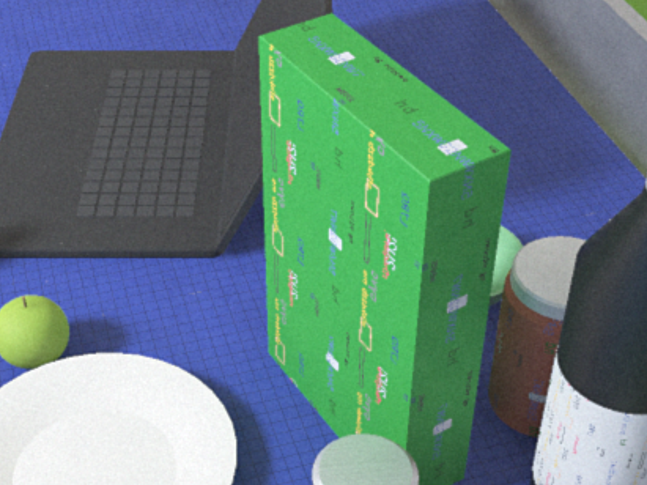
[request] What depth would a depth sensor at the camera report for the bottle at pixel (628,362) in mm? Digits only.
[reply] 673
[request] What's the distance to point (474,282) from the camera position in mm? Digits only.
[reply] 715
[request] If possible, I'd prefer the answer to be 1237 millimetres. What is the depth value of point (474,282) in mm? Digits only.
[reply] 715
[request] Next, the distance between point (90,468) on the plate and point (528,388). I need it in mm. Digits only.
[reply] 334
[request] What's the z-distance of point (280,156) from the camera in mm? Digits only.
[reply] 794
